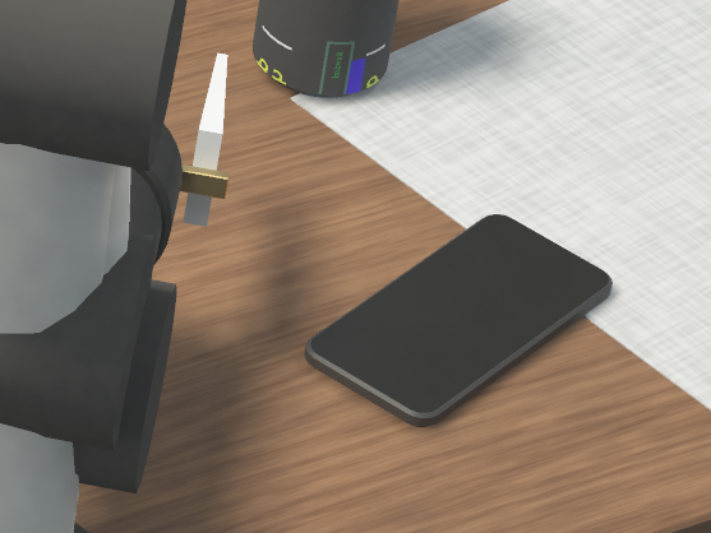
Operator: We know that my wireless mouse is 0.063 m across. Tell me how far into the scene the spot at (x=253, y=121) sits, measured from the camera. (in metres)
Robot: ~2.69 m
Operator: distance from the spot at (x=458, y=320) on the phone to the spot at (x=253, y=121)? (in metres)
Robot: ~0.18 m
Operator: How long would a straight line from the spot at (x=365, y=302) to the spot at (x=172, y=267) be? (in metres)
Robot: ~0.09 m
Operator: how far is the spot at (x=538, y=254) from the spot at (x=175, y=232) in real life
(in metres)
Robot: ~0.17 m
